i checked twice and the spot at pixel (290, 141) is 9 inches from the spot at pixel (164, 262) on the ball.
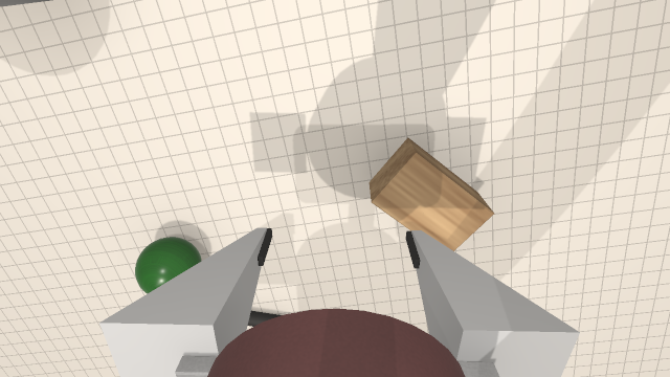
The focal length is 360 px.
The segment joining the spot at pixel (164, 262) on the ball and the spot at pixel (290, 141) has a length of 9 inches.
